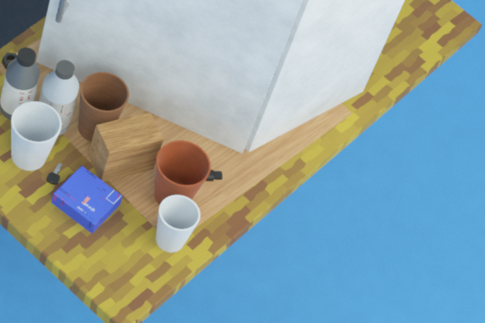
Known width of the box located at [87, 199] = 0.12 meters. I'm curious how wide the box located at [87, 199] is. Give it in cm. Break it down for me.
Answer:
True size = 12.0 cm (as stated)
So the width is 12.0 cm.
